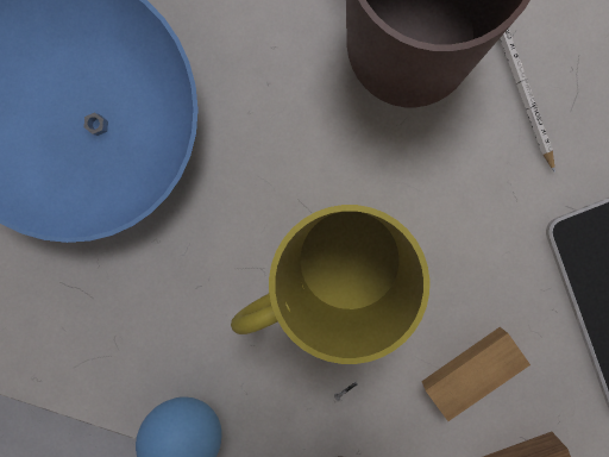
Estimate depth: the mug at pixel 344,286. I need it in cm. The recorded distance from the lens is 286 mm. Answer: 28.6 centimeters.
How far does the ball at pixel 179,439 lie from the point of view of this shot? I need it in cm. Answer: About 25.7 centimeters.
